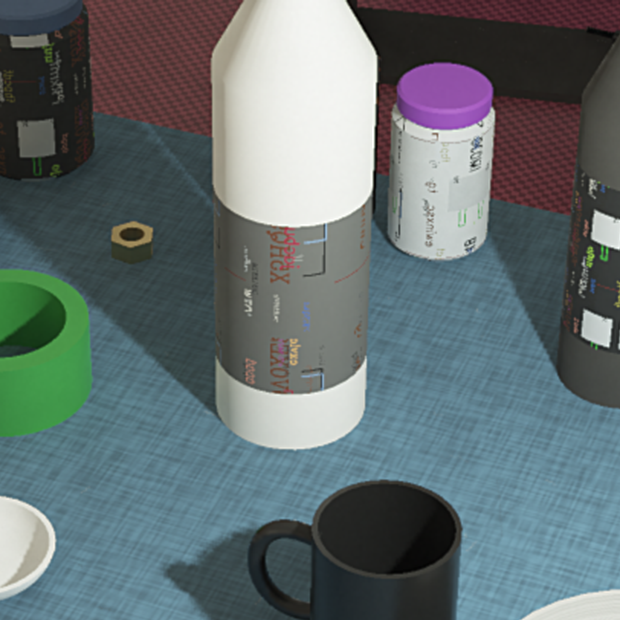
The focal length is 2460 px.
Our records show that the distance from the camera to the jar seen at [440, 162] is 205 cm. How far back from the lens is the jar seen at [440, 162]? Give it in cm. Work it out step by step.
Depth = 205.0 cm, as given
Answer: 205.0 cm
